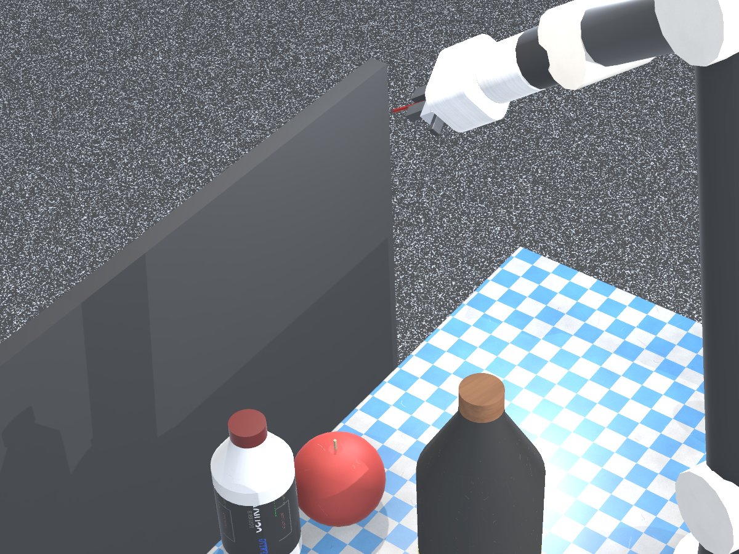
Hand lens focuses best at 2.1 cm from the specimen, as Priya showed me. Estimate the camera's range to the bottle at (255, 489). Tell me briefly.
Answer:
123.7 cm from the camera.
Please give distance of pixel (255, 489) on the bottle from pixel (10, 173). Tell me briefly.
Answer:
Around 213.4 cm, point to point.
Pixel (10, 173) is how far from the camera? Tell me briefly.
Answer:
Looks like 323.5 cm.
